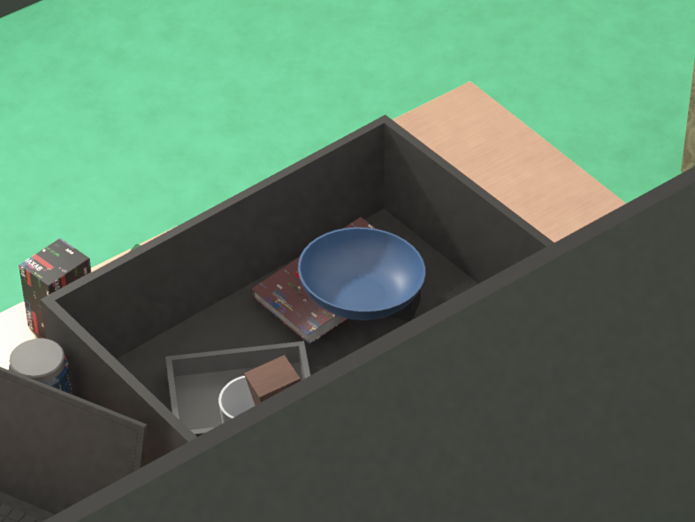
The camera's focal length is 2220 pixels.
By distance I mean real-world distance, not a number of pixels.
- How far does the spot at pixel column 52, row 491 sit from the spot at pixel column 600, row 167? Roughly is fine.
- 188cm
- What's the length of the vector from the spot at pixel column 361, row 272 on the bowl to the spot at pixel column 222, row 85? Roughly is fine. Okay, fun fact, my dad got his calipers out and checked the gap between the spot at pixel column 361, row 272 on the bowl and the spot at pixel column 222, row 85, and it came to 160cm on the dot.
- 160cm
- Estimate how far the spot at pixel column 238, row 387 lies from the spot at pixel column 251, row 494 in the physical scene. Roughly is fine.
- 63cm
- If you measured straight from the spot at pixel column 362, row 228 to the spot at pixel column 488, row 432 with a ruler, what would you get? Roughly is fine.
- 66cm
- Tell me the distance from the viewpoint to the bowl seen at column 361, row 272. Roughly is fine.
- 314cm
